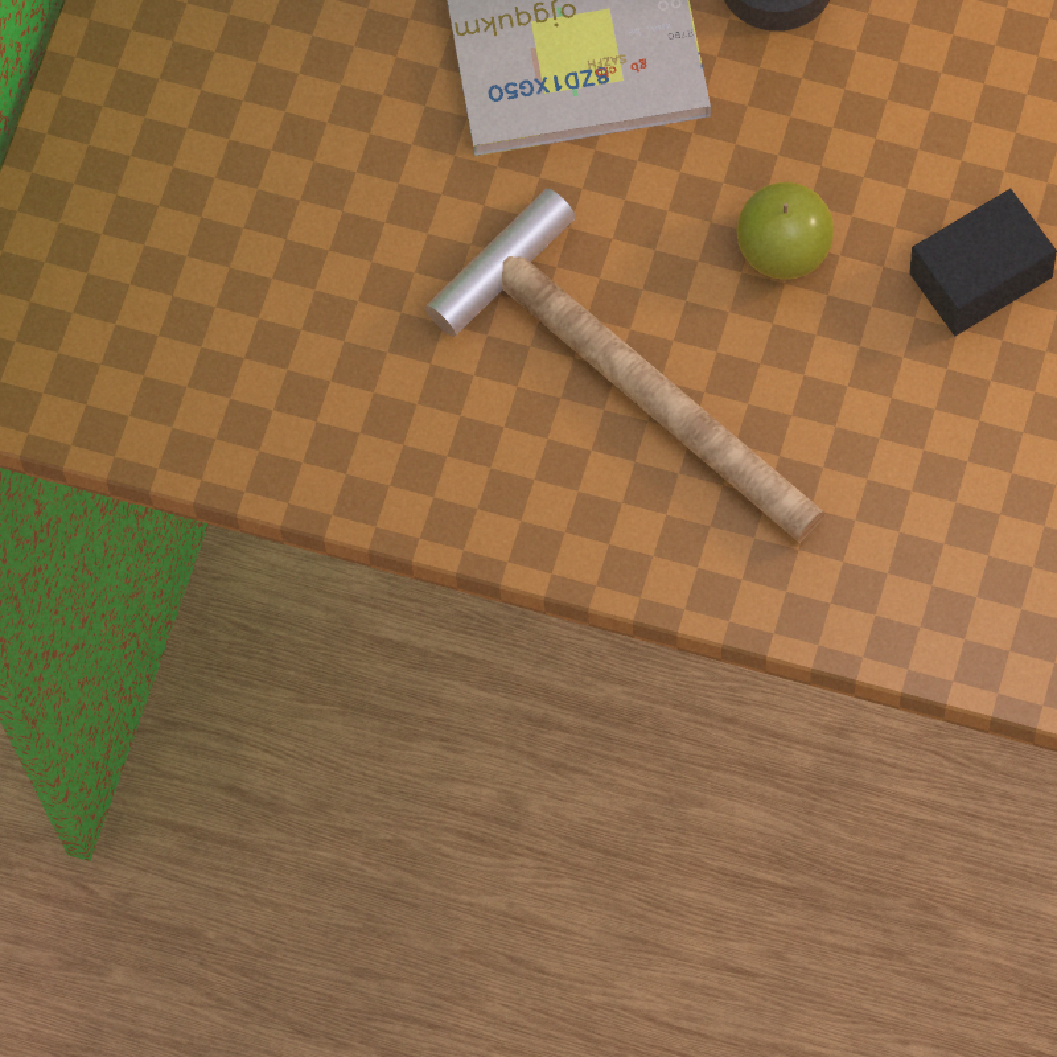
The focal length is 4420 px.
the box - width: 0.08 meters
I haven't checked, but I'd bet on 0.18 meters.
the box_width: 0.08 meters
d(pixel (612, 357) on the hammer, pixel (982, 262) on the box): 0.24 meters
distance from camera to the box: 2.77 meters
